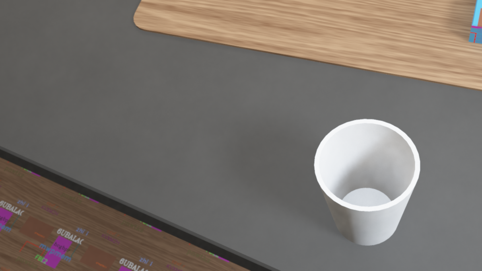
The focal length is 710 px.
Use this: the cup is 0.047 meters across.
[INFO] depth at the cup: 0.379 meters.
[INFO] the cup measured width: 0.047 meters.
